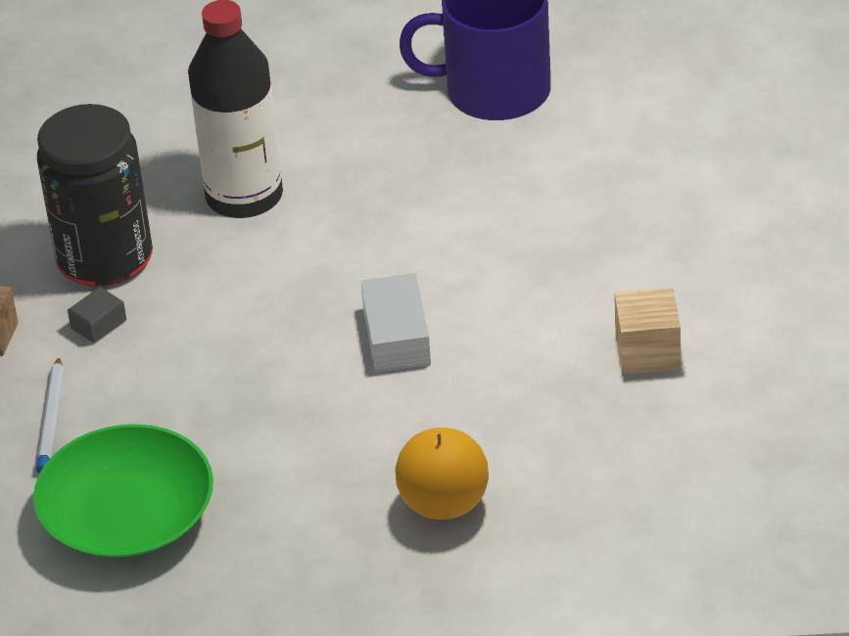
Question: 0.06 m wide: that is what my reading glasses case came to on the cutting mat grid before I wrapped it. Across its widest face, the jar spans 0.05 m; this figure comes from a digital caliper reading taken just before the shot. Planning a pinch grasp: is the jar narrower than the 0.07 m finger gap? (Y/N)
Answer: Y.

